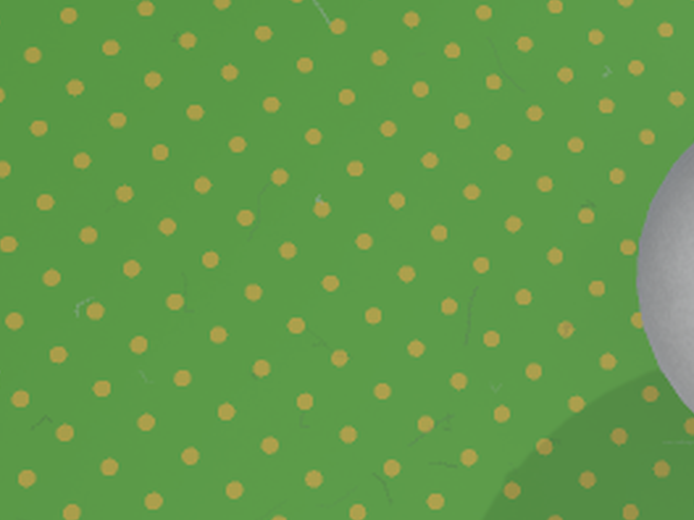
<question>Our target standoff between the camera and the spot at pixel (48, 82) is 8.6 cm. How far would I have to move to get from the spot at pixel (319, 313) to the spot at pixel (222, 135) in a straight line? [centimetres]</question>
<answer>3.4 cm</answer>
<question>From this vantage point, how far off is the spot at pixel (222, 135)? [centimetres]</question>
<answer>20.4 cm</answer>
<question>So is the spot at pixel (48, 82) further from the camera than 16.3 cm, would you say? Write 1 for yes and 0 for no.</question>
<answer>1</answer>
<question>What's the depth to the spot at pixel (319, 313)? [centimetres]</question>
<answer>19.8 cm</answer>
